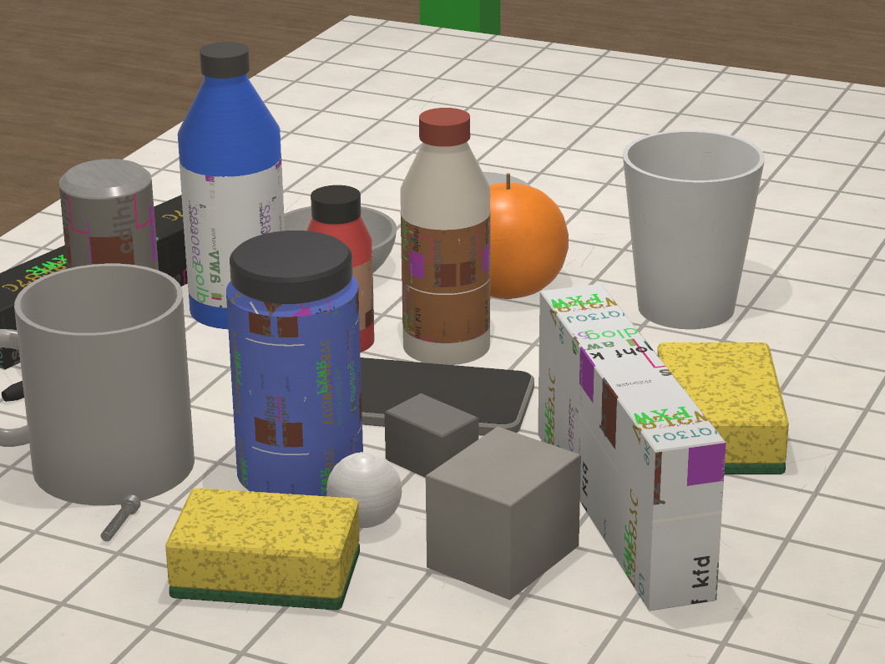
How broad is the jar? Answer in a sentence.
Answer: My estimate is 2.7 in.
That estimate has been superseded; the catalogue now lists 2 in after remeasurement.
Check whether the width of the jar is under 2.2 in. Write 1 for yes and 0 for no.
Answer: 1
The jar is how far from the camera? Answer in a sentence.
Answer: The depth is 32.7 in.
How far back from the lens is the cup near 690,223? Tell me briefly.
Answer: 38.2 in.
